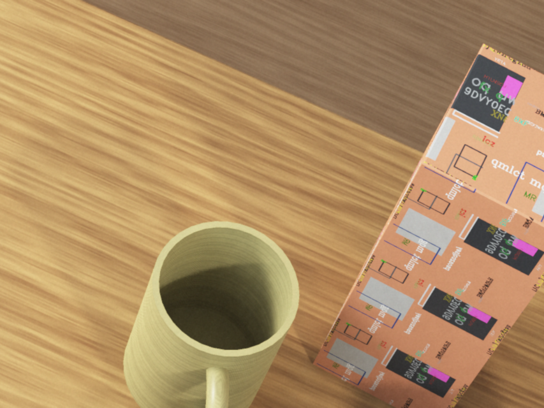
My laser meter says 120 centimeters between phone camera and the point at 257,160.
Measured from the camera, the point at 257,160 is 120 centimeters away.
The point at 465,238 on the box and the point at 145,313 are 17.2 centimeters apart.
